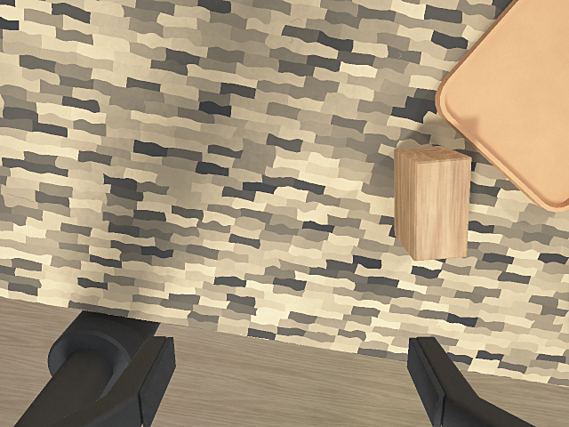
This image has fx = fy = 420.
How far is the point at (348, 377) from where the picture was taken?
About 140.9 centimetres from the camera.

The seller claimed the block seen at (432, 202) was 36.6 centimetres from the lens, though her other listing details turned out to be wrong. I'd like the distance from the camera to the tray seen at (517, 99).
37.7 centimetres, roughly.

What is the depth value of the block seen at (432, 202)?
33.8 centimetres, roughly.

